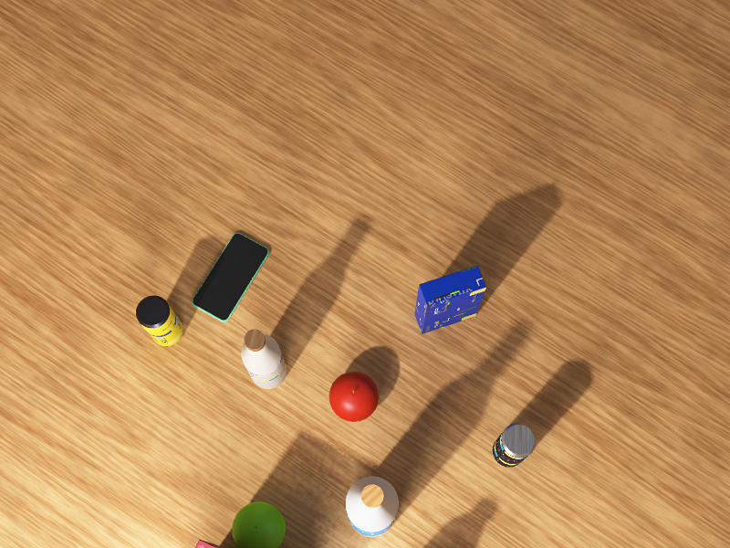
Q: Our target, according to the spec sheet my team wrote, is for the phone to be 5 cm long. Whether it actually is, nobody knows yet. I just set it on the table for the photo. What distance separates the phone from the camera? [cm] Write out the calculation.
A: True size ≈ 14.7 cm
Opposite edges: (207, 313), (253, 240)
Apparent size = √((253 - 207)² + (313 - 240)²) = 86 px
Focal length ≈ 1070 px
Depth = focal length × true size / apparent size = 1070 × 14.7 / 86 = 182.9 cm
